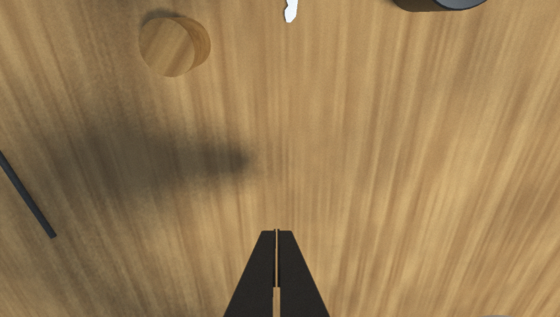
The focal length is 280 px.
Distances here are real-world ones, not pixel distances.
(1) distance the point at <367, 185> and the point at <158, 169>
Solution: 136 mm
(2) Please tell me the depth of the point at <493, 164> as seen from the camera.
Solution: 171 mm
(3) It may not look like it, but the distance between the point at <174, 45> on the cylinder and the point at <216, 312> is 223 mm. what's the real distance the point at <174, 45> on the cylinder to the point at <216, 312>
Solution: 223 mm
